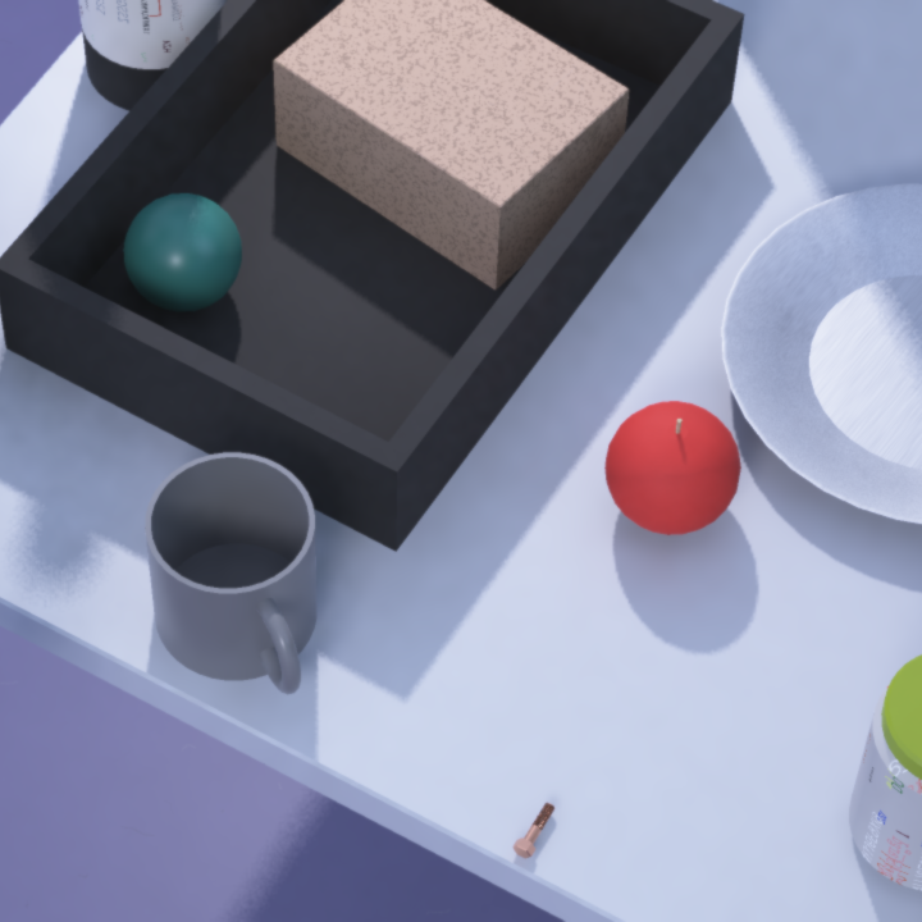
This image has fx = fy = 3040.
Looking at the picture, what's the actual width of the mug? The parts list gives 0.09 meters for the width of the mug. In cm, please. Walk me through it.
True span = 9.0 cm (given)
No estimate is needed, so the answer is 9.0 cm.
